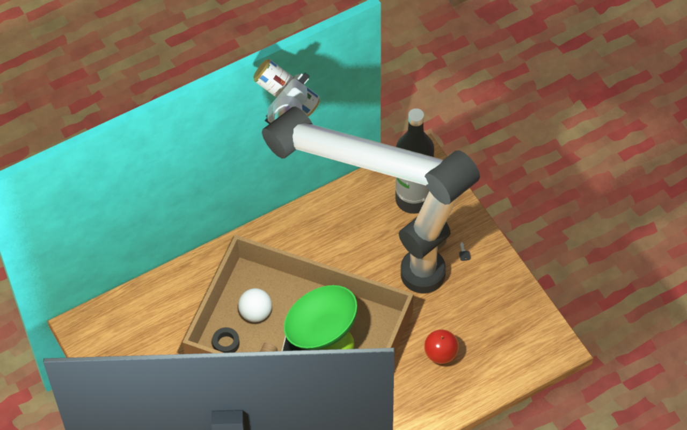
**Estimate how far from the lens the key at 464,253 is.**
Looks like 12.5 ft.

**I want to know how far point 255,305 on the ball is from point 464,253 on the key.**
About 1.5 ft apart.

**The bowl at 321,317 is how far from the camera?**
Its depth is about 12.1 ft.

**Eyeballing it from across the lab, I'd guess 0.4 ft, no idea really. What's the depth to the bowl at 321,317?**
Roughly 12.1 ft from the viewpoint.

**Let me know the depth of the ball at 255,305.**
It's roughly 12.1 ft from the lens.

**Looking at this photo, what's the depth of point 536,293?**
12.4 ft from the camera.

